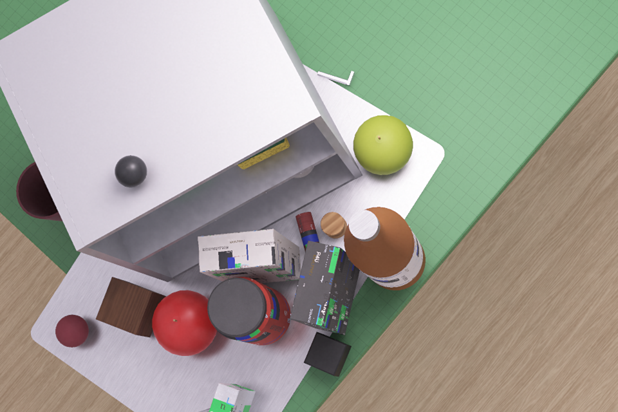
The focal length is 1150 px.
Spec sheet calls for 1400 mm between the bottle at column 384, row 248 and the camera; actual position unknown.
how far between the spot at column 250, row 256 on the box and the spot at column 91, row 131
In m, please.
0.24
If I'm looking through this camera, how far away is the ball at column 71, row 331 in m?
1.48
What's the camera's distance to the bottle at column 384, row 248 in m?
1.23
